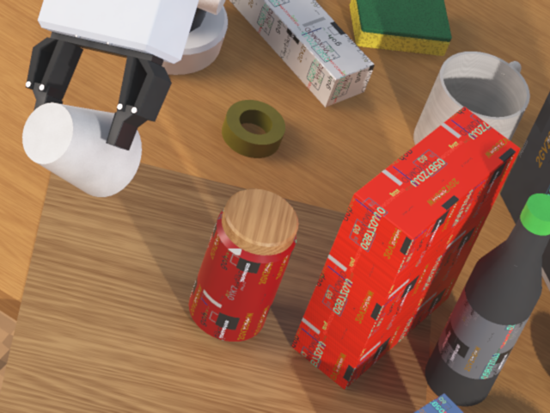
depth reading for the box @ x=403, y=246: 1.79 m
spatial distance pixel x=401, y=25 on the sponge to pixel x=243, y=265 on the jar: 0.46 m
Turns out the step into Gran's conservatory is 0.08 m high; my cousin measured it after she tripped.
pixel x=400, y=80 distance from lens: 2.2 m
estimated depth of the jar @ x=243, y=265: 1.85 m
